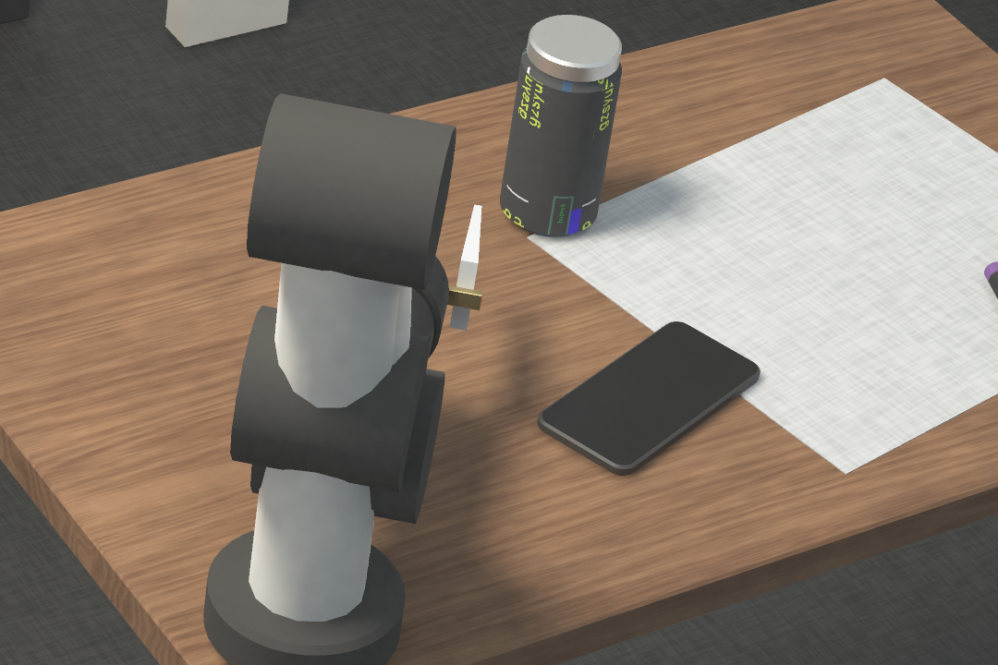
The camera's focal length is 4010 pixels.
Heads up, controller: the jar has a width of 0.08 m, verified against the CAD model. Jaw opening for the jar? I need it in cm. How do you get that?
True size: about 8.0 cm, as given
There's nothing to calculate: the width is 8.0 cm.
